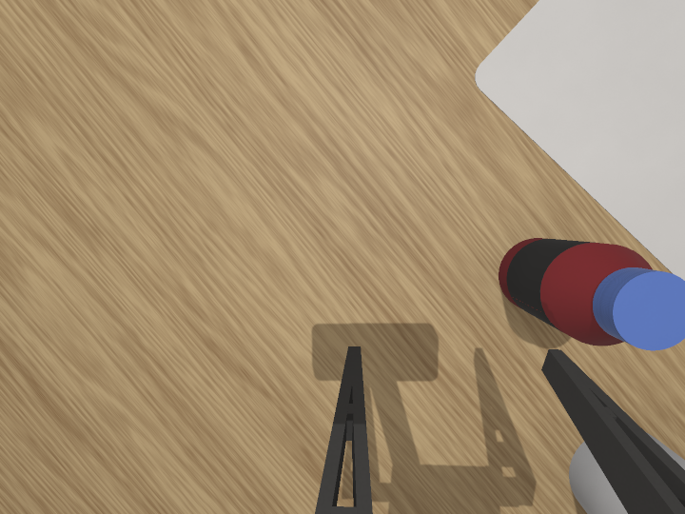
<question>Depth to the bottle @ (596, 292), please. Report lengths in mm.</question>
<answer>About 154 millimeters.</answer>
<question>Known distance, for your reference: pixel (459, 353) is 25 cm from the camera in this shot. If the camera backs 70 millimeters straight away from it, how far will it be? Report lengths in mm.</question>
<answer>320 millimeters.</answer>
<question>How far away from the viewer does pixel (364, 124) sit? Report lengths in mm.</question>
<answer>About 242 millimeters.</answer>
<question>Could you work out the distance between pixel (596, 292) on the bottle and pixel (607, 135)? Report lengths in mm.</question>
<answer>About 131 millimeters.</answer>
